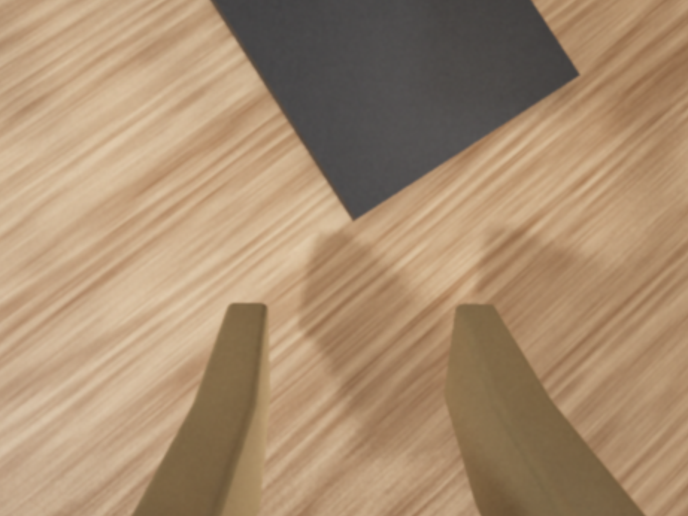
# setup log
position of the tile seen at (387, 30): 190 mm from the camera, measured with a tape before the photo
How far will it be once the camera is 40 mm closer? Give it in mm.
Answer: 150
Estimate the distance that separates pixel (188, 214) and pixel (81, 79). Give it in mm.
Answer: 52
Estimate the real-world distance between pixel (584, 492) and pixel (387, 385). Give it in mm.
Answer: 101
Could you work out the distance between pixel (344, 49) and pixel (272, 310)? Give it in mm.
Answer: 85
